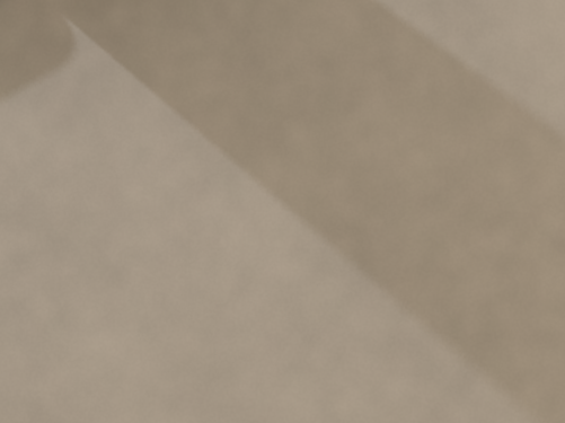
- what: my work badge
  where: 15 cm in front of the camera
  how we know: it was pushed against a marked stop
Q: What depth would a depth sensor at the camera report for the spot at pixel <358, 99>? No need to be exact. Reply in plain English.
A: 60 cm, roughly.
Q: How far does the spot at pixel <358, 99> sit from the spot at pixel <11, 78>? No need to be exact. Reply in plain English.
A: Approximately 10 cm.
